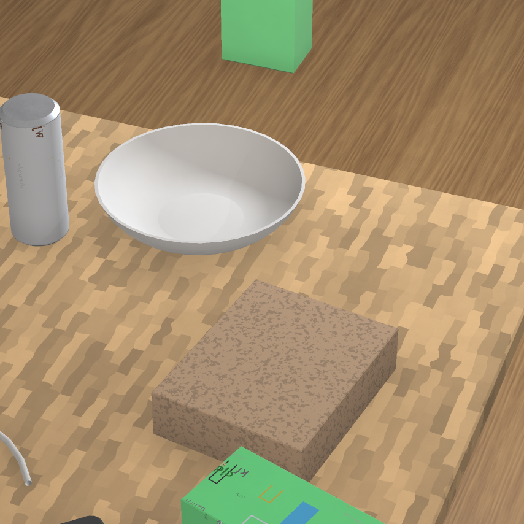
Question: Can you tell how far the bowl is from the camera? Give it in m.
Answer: 1.6m

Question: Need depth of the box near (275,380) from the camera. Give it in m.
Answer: 1.32m

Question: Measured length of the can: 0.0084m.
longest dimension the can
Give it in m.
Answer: Roughly 0.14m. The 0.0084m figure must have the wrong number or unit.

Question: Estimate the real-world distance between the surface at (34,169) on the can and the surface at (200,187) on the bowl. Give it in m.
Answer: 0.19m

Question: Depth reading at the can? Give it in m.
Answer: 1.48m

